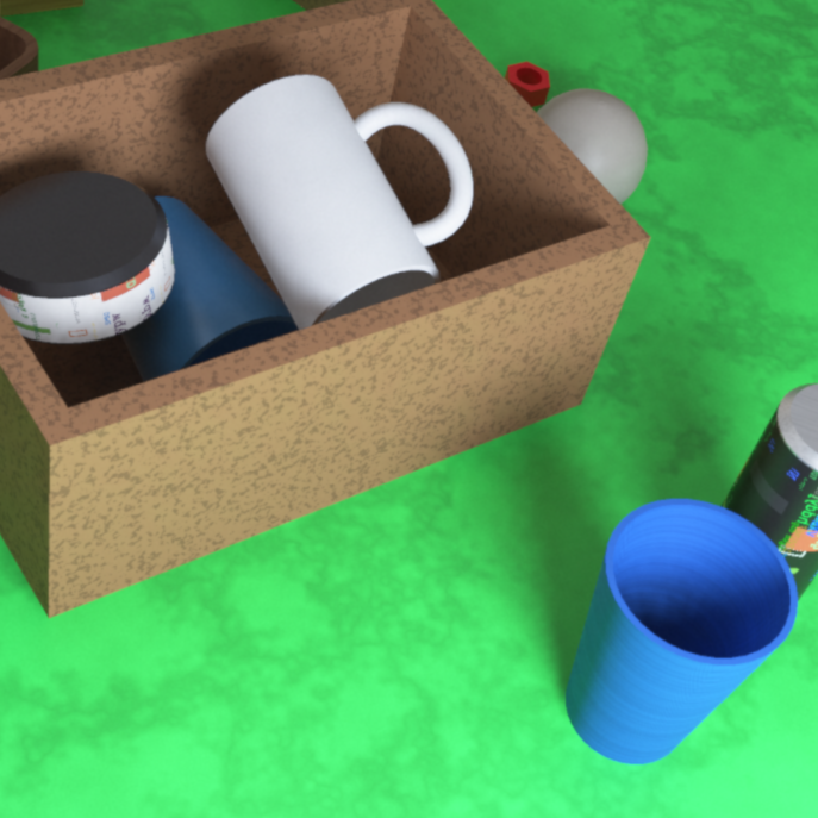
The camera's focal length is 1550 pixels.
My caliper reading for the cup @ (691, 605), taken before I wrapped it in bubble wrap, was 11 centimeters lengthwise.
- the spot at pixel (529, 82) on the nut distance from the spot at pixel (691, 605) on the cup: 38.9 centimeters.
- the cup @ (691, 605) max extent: 11 centimeters.
